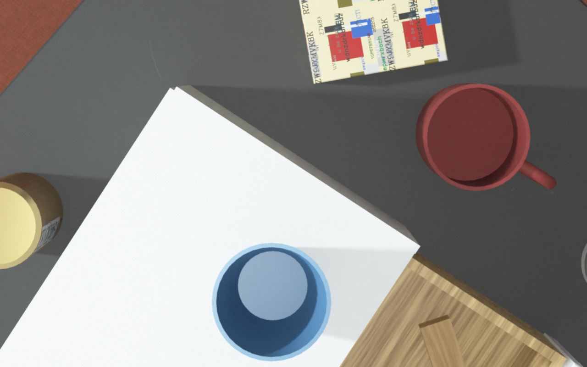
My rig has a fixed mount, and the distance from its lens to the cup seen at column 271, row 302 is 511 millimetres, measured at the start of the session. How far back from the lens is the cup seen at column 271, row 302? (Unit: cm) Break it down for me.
Distance = 51.1 cm, as given
Answer: 51.1 cm
